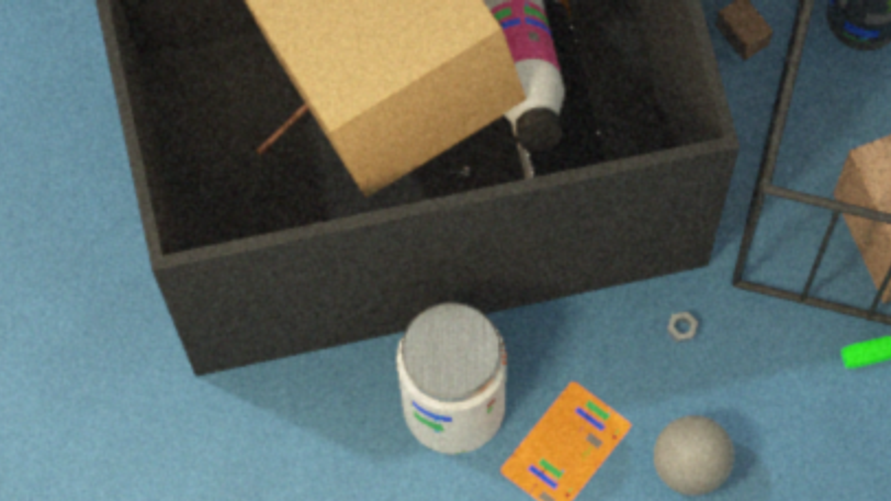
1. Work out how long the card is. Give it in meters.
0.08 m
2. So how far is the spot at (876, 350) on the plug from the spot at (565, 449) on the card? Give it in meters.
0.24 m
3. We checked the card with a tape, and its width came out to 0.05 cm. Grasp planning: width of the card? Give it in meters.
Roughly 0.05 m. The 0.05 cm figure must have the wrong number or unit.
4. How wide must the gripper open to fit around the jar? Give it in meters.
0.07 m
